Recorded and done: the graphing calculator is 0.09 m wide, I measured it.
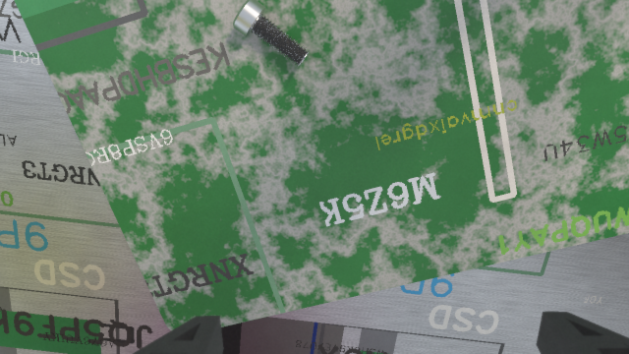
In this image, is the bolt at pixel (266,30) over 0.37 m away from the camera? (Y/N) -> N
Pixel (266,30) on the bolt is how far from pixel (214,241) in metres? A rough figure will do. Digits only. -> 0.14
